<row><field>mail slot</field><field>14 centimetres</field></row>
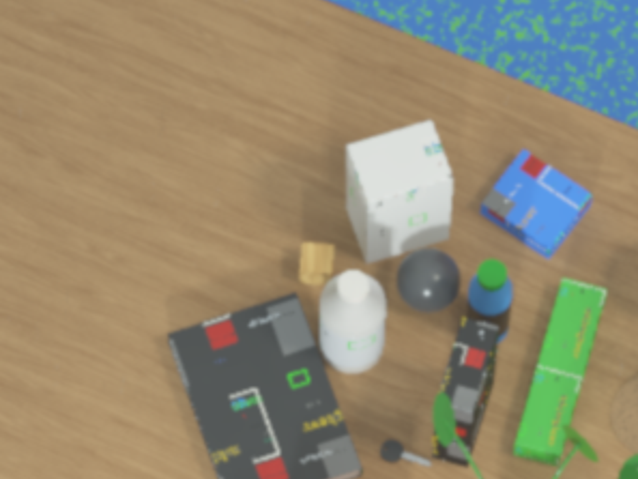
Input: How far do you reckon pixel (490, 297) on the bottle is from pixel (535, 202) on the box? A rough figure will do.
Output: Just about 17 centimetres.
